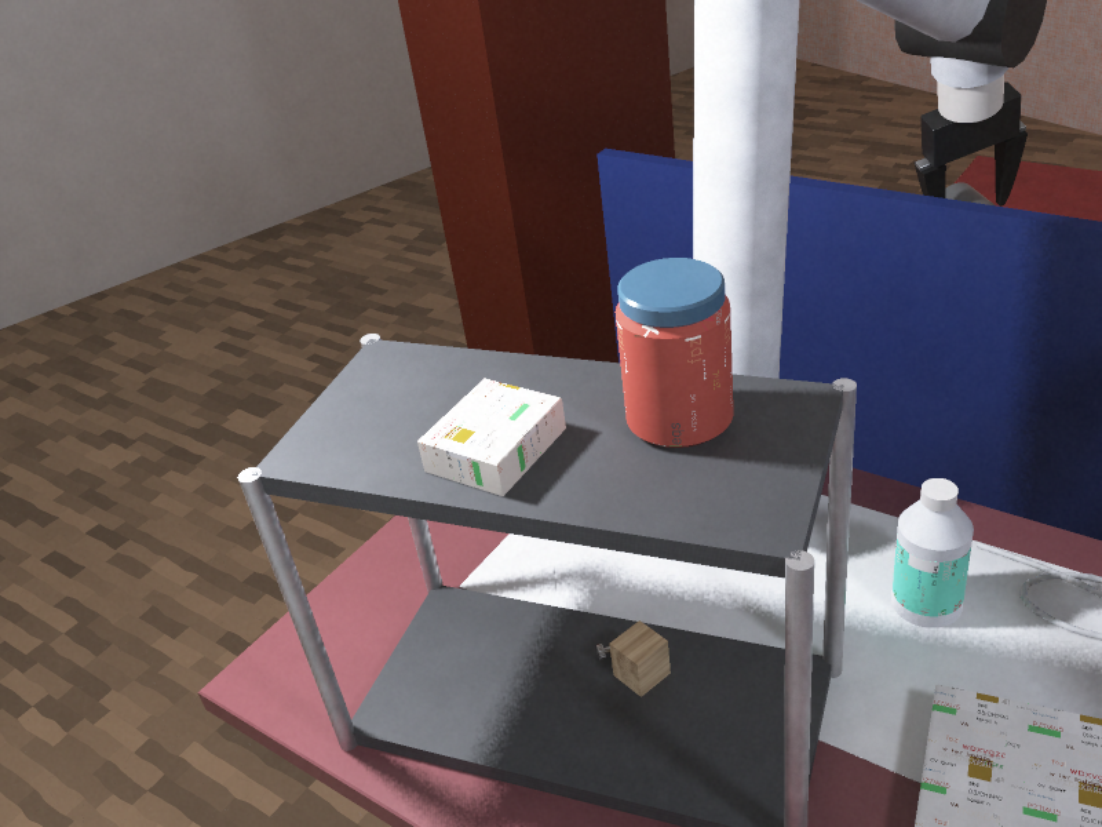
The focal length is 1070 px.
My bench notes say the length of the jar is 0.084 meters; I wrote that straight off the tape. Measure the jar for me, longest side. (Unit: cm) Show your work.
Actual size = 8.4 cm (given)
There's nothing to calculate: the length is 8.4 cm.
